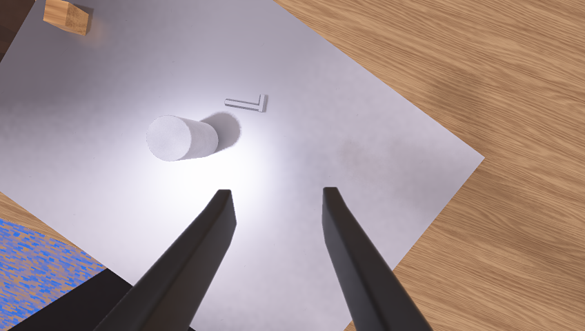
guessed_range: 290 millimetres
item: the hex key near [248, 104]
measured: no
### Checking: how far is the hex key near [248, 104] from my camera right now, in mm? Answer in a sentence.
The depth of the hex key near [248, 104] is 307 millimetres.

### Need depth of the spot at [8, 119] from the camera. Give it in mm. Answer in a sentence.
The spot at [8, 119] has a depth from the camera of 330 millimetres.

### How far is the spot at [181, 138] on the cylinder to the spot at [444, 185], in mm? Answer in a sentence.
From the spot at [181, 138] on the cylinder to the spot at [444, 185] it is 316 millimetres.

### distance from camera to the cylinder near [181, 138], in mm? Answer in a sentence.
The camera is separated from the cylinder near [181, 138] by 243 millimetres.

